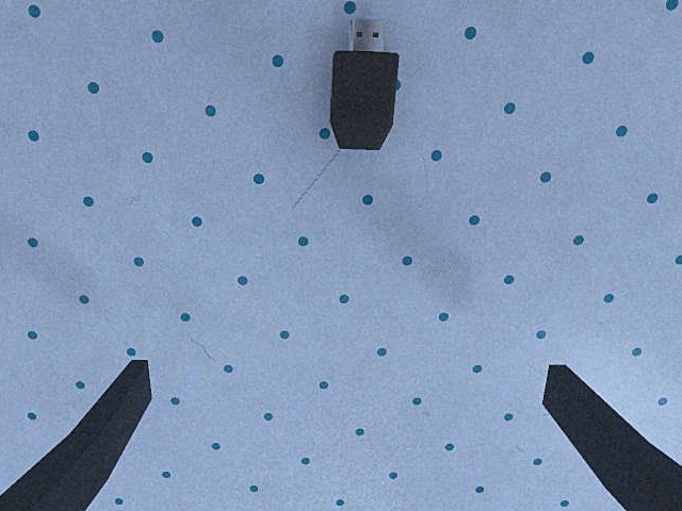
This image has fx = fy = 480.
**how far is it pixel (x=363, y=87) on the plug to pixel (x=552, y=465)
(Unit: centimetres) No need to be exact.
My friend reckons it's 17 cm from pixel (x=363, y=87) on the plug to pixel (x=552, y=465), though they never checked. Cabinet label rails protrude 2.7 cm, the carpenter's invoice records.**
I'd say 13 cm.

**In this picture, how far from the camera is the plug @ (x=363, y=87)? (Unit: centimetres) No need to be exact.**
Its depth is about 11 cm.

